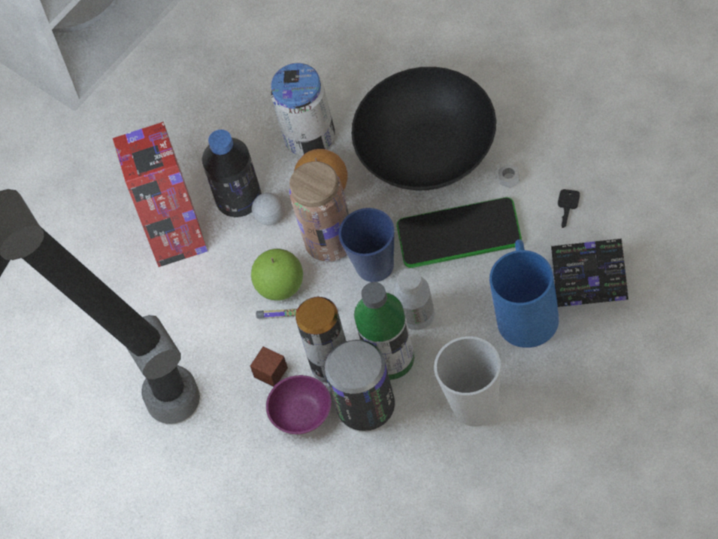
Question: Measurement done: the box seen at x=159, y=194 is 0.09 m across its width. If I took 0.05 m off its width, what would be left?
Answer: 0.04 m.

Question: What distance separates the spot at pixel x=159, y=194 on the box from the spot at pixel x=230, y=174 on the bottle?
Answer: 0.15 m.

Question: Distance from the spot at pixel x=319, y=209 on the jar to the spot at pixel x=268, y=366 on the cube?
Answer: 0.27 m.

